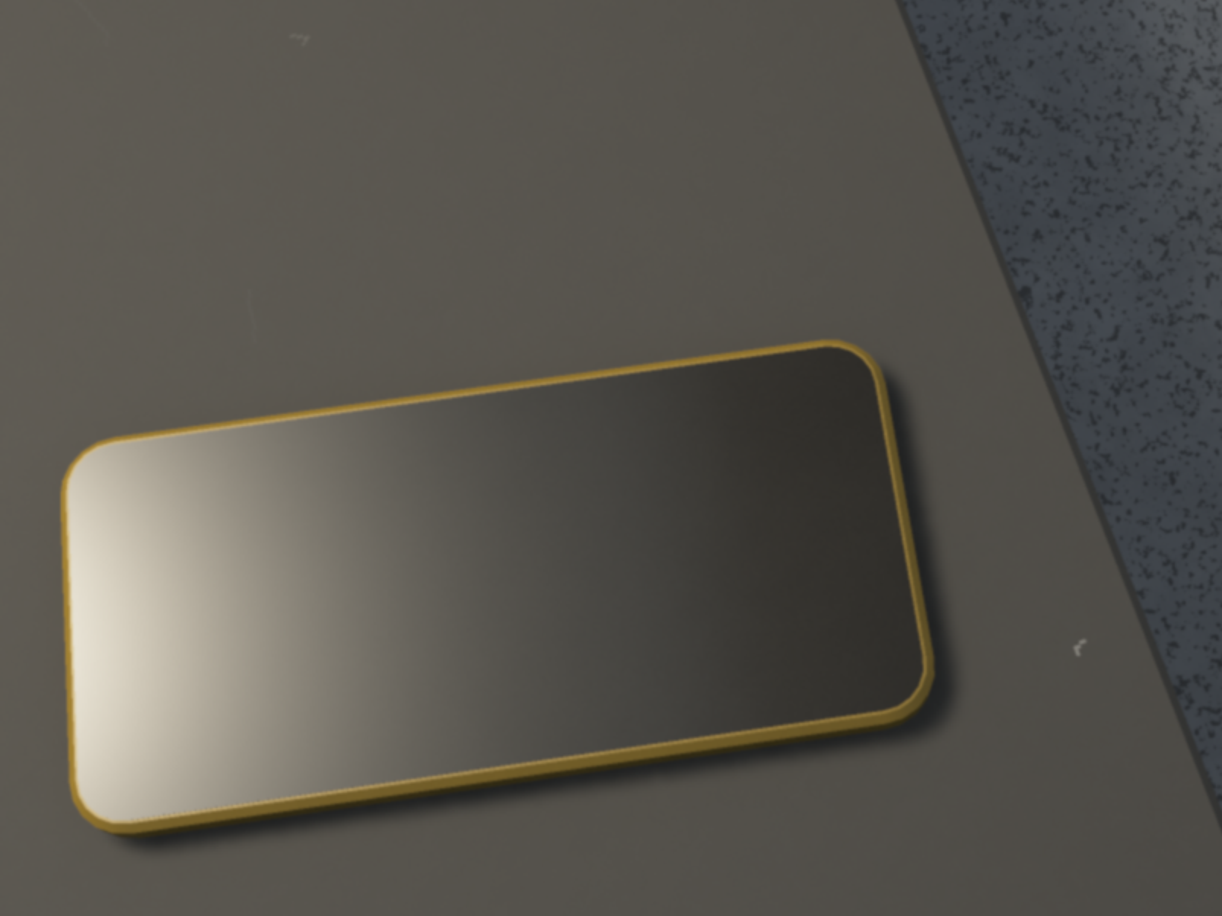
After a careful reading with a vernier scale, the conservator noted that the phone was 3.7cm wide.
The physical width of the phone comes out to 3.7cm.
